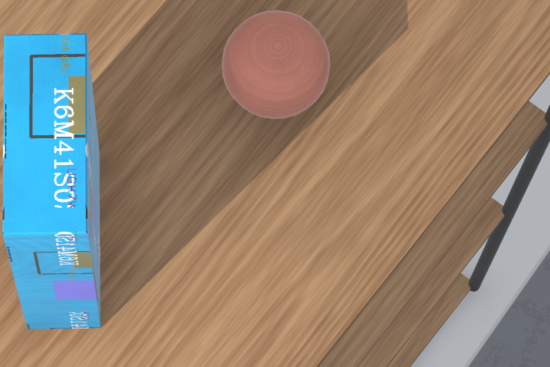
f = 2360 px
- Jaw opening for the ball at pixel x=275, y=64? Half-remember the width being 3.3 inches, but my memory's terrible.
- around 2.2 inches
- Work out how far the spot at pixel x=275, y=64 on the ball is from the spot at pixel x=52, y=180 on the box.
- around 7.6 inches
